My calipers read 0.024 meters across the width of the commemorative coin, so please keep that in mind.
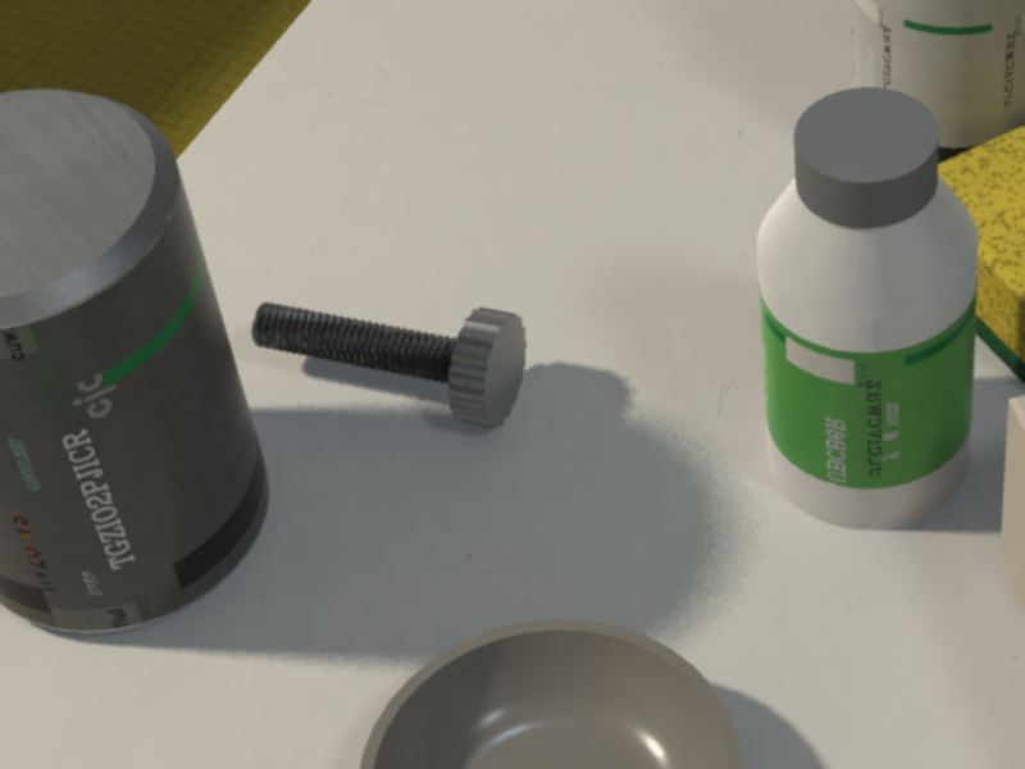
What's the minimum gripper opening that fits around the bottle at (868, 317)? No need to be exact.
0.05 meters.
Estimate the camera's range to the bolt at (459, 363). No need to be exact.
0.57 meters.
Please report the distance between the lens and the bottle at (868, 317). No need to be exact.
0.5 meters.
